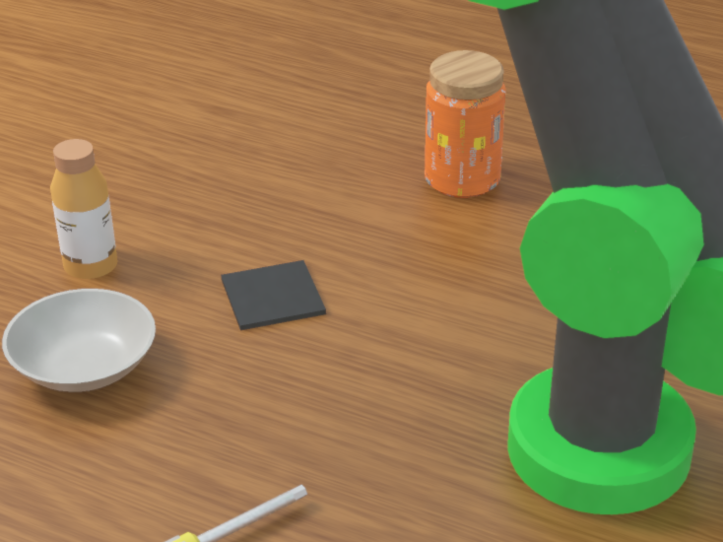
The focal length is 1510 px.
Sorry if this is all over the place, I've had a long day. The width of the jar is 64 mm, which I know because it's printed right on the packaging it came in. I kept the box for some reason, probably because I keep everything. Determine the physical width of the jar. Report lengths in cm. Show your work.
Physical span ≈ 6.4 cm (given)
There's nothing to calculate: the width is 6.4 cm.
